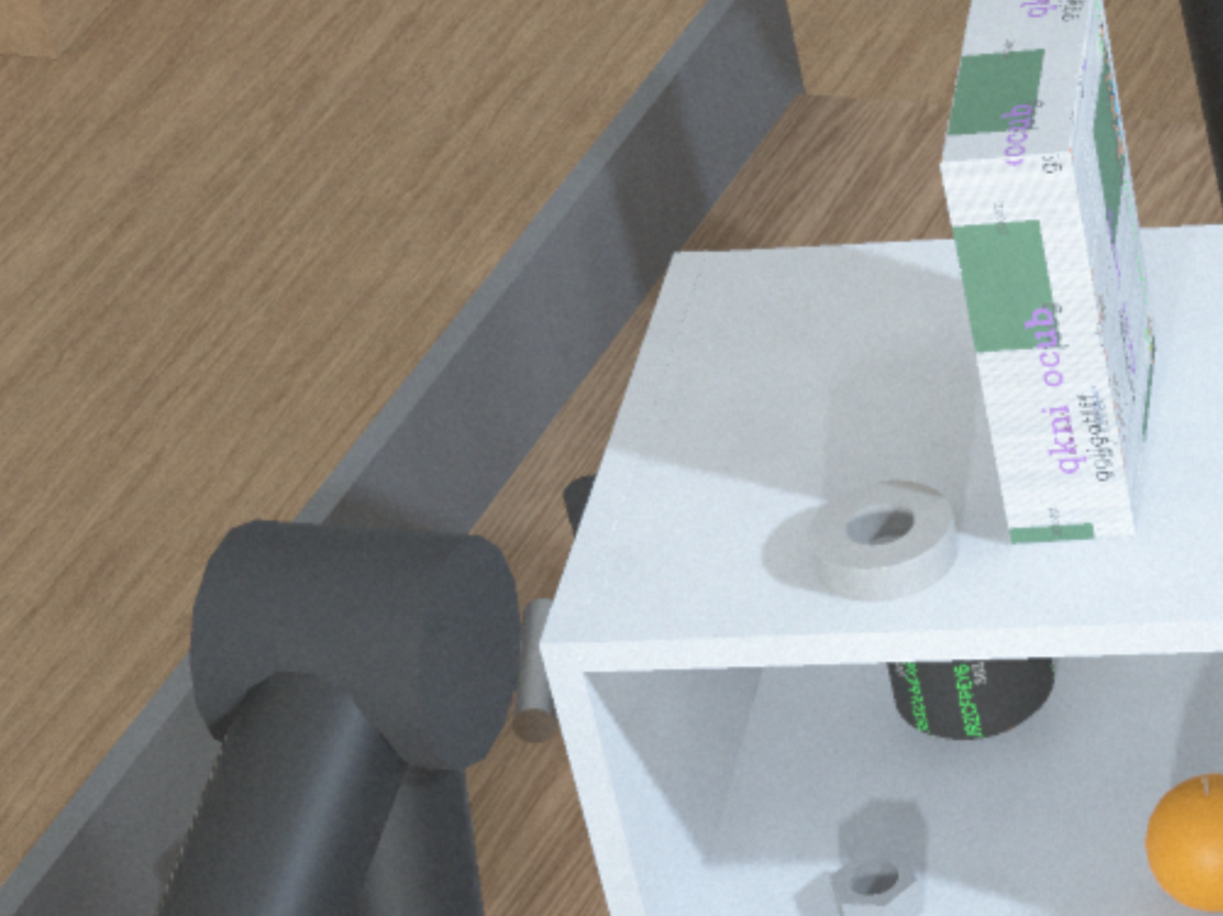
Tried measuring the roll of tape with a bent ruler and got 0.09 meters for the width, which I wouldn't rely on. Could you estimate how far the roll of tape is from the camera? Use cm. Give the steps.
Actual size ≈ 6.4 cm
Edge pixels: (815, 556), (953, 525)
Size in pixels = √((953 − 815)² + (556 − 525)²) = 141 px
Focal length ≈ 4590 px
Depth = focal length × actual size ÷ size in pixels = 4590 × 6.4 ÷ 141 = 208.3 cm
